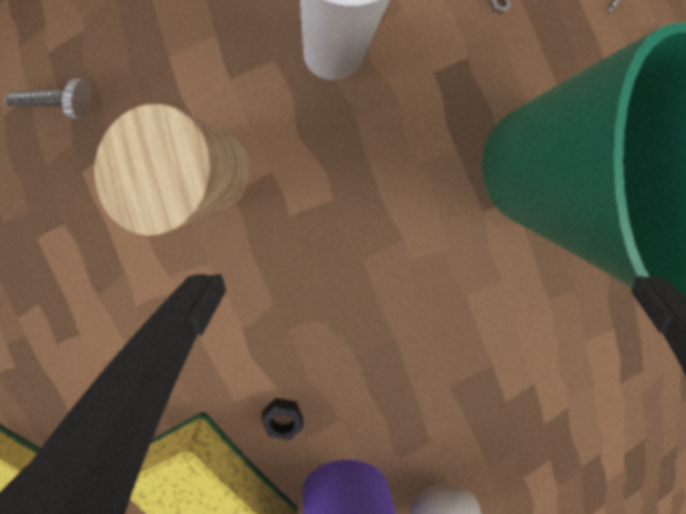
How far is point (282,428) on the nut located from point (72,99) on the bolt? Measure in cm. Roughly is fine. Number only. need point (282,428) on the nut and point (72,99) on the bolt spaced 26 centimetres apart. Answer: 19
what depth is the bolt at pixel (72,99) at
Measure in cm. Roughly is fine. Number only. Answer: 15
